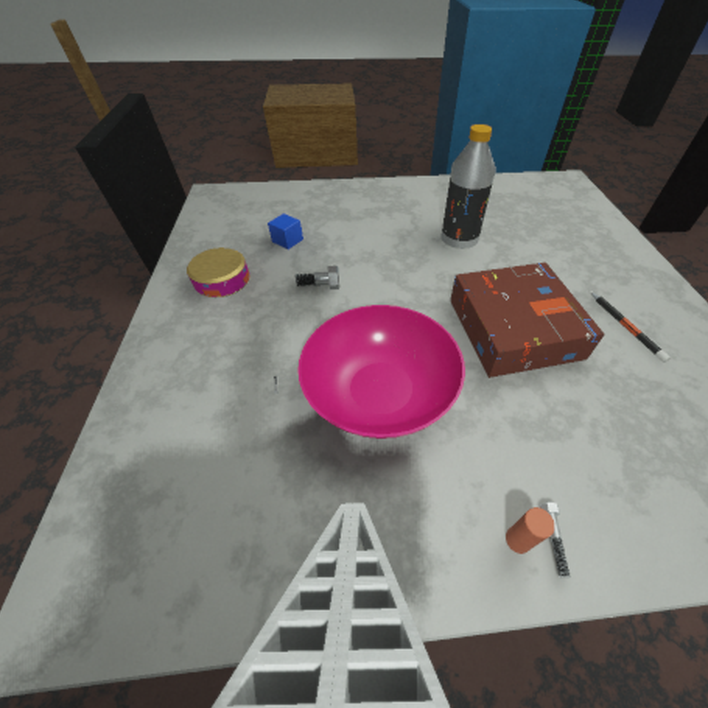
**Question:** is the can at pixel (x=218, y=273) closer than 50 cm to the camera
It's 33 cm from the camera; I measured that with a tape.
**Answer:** Yes

